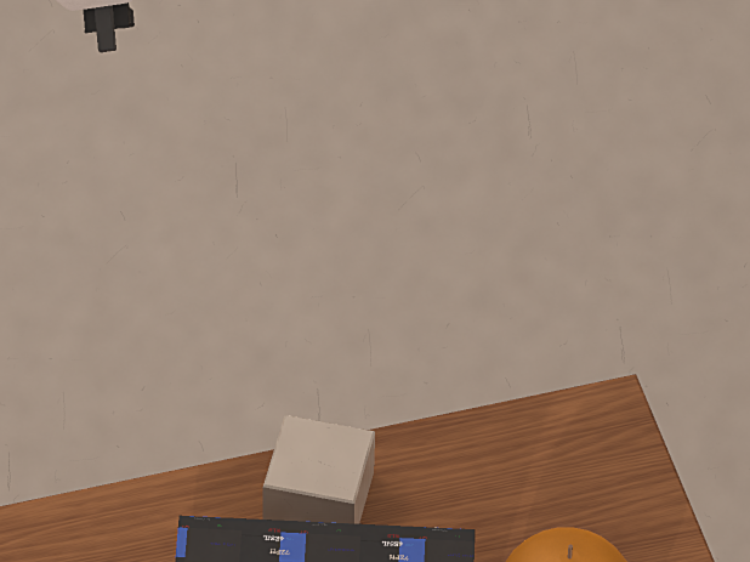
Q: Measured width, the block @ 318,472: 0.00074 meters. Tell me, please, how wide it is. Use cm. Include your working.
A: 0.00074 meters can't be right, so I'll go by the picture.
Depth ≈ 284.1 cm
Endpoints: (269, 466), (370, 484)
Span in the image = √((370 - 269)² + (484 - 466)²) = 103 px
Focal length ≈ 4840 px
True span = depth · span in the image / focal length = 284.1 · 103 / 4840 = 6.0 cm
